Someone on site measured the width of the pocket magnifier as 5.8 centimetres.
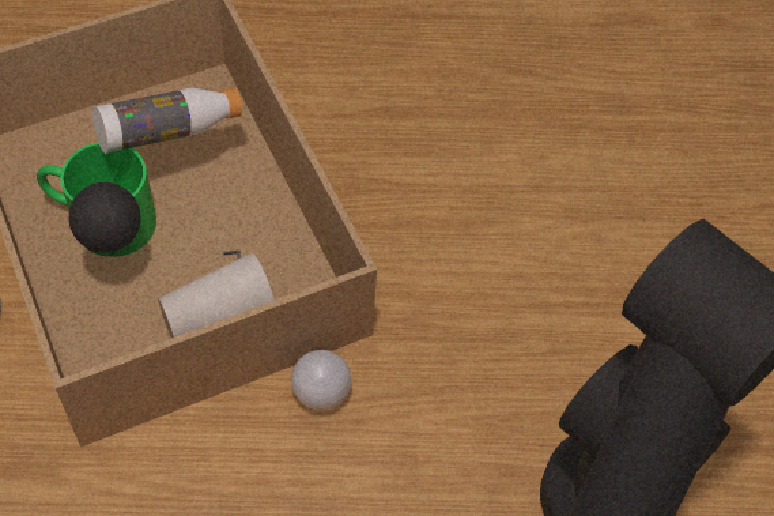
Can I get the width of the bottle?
~4.5 centimetres.
